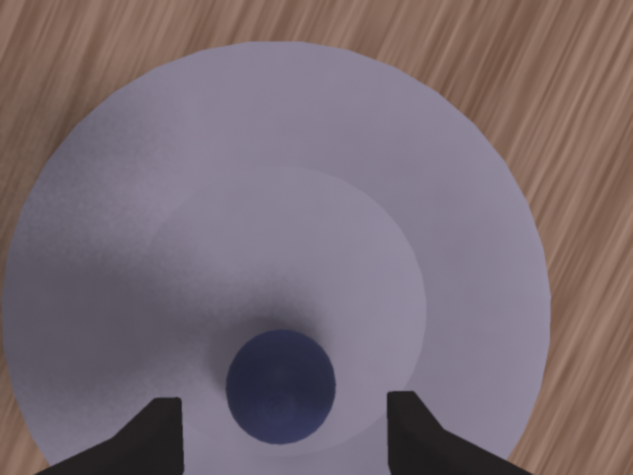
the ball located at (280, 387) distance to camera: 158 mm
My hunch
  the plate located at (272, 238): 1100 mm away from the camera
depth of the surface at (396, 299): 199 mm
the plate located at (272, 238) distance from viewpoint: 197 mm
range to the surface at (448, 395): 196 mm
